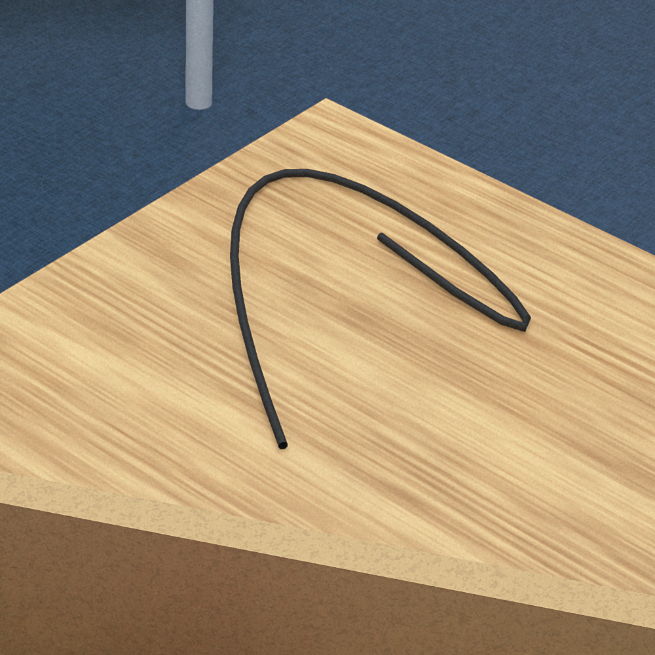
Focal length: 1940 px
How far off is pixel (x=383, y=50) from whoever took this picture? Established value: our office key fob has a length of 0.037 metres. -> Roughly 2.18 metres
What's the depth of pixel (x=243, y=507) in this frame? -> Roughly 0.65 metres
